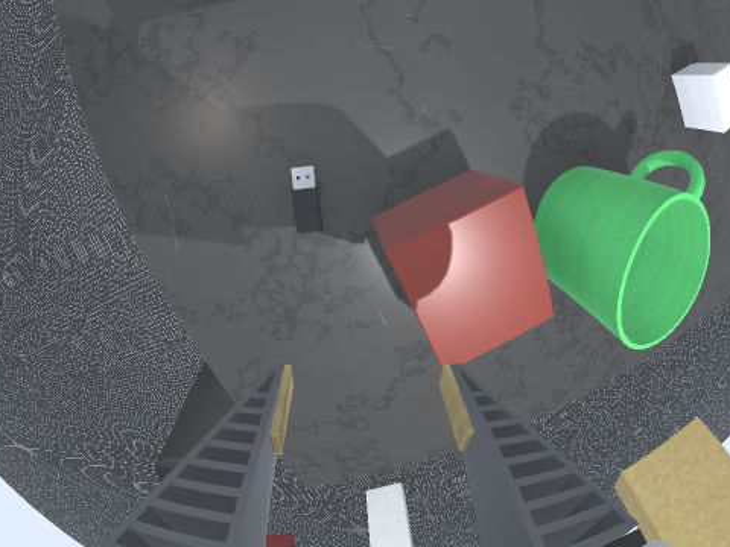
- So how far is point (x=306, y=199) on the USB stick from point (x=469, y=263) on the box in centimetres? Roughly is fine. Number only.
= 9
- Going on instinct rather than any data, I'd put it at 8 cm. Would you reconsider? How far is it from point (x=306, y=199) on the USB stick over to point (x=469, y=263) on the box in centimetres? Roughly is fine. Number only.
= 9
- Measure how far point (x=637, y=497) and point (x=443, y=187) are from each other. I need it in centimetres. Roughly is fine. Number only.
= 278
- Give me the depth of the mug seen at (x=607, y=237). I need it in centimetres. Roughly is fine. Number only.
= 13
